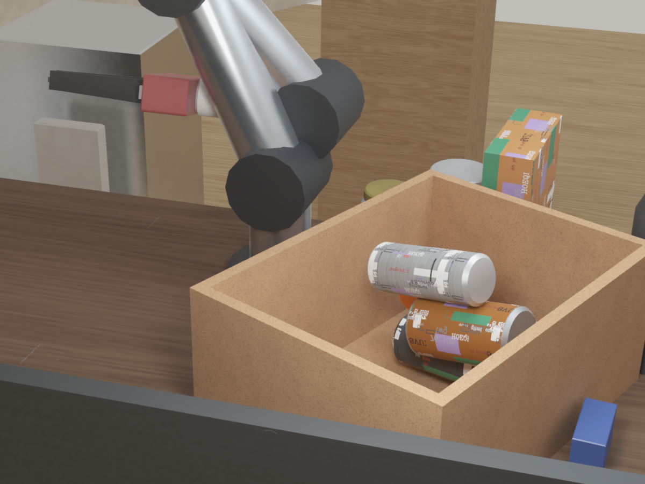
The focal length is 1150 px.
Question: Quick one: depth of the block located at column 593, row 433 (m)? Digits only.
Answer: 1.117

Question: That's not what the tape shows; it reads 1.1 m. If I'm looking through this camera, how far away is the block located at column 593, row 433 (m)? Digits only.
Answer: 1.1

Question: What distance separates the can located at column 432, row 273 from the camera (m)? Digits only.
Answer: 1.122

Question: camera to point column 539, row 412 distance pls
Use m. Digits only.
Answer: 1.086

